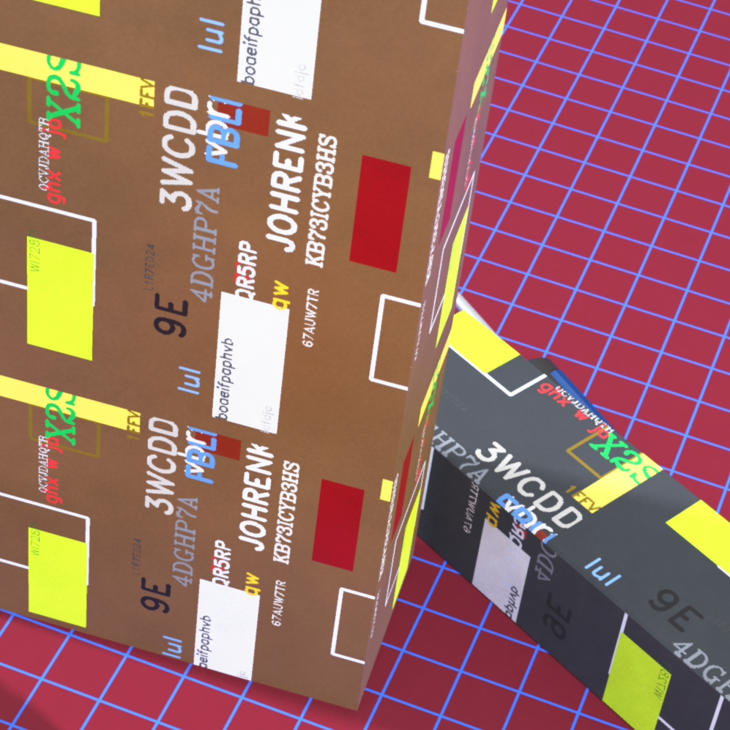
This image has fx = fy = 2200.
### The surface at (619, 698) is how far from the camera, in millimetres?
Somewhere near 563 millimetres.

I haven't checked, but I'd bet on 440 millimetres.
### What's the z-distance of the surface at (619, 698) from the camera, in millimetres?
The surface at (619, 698) sits about 563 millimetres away.

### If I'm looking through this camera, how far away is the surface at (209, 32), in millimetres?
About 435 millimetres.

